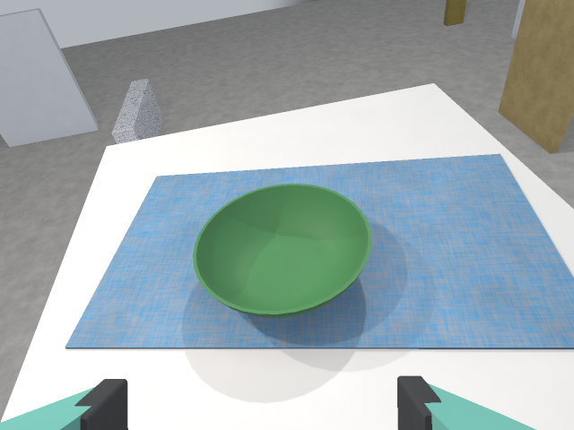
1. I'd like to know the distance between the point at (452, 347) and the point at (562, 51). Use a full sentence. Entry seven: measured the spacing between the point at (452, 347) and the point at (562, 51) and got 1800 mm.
A string stretched from the point at (452, 347) to the point at (562, 51) would measure 1800 mm.
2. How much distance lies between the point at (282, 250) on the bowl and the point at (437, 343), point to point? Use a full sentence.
In the real scene, the point at (282, 250) on the bowl and the point at (437, 343) are separated by 160 mm, point to point.
